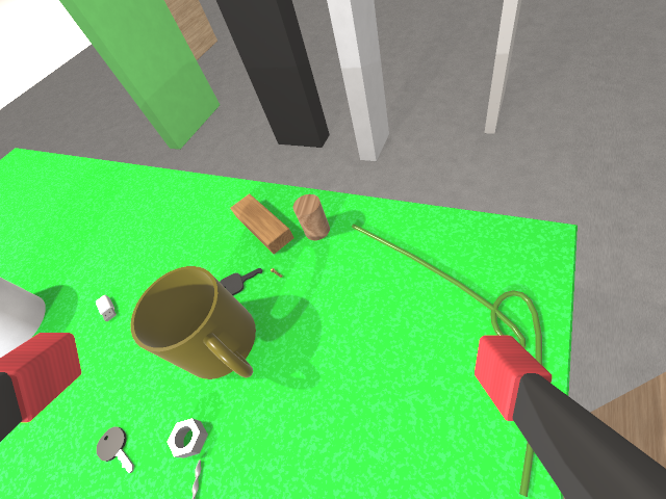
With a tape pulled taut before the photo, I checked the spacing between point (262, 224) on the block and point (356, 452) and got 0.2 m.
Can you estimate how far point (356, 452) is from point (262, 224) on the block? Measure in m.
0.2 m.
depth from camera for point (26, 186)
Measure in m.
0.49 m.
